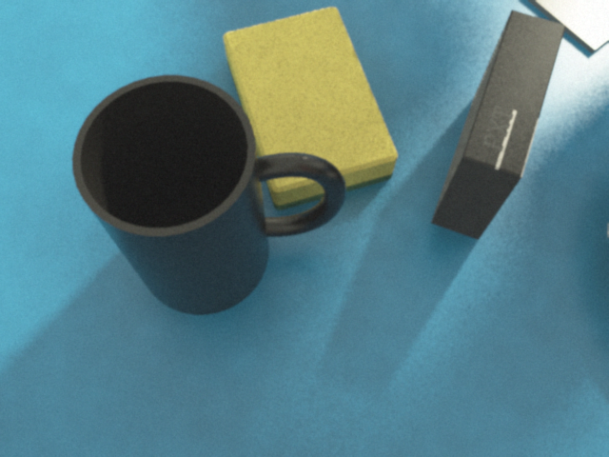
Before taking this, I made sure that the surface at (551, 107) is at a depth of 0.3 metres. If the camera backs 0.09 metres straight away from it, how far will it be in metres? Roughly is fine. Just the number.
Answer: 0.39
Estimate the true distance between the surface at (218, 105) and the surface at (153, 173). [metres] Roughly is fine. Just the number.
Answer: 0.05
